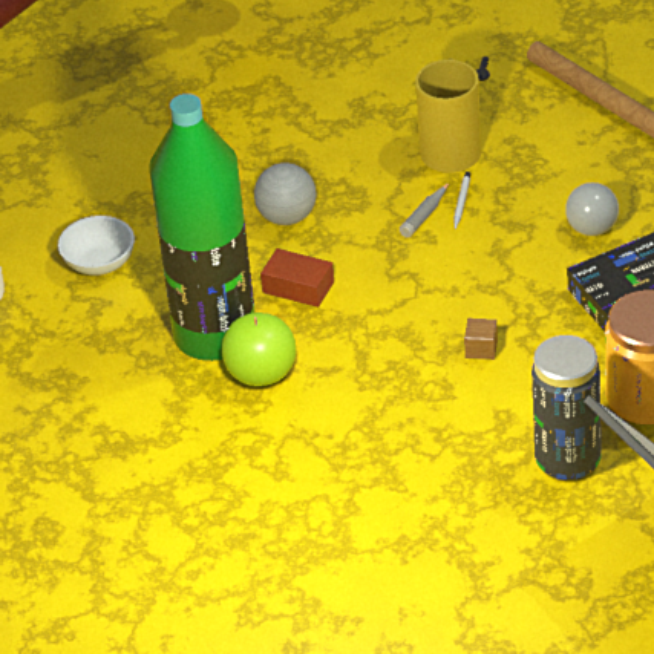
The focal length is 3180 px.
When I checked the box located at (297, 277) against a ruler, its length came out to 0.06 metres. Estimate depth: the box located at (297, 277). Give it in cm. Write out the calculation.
Real size = 6.0 cm (as stated)
Edges: (264, 269), (331, 286)
Apparent size = sqrt((331 - 264)**2 + (286 - 269)**2) = 69 px
Depth = focal length * real size / apparent size = 3180 * 6.0 / 69 = 276.5 cm
